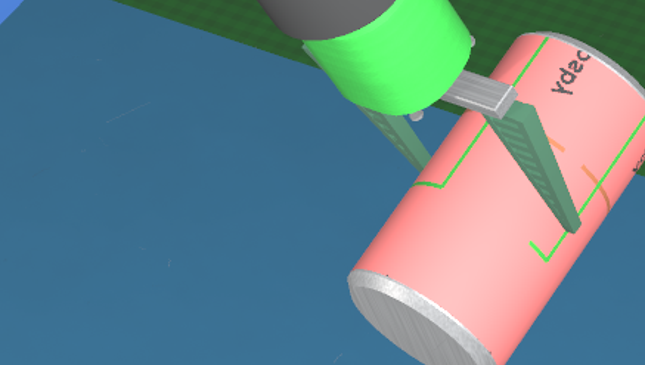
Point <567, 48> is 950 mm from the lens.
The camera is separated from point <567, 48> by 950 mm.
